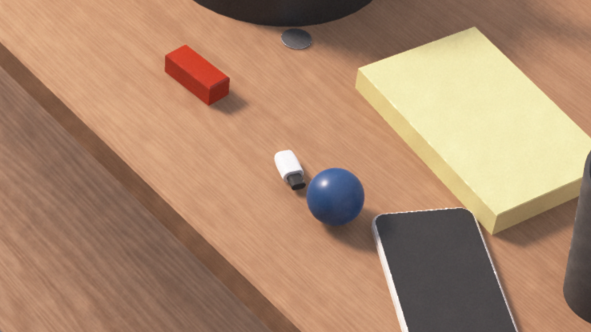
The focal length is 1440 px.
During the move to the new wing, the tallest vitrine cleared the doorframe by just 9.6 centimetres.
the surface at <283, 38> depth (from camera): 112.4 centimetres
